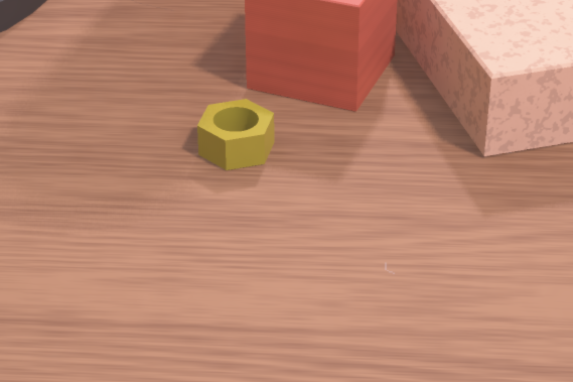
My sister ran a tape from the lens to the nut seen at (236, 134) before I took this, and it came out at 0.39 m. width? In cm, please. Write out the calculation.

Depth = 39.0 cm (as stated)
Edge pixels: (197, 134), (273, 134)
Span in pixels = 273 - 197 = 76 px
Focal length: about 1390 px
Real span = depth * span in pixels / focal length = 39.0 * 76 / 1390 = 2.1 cm
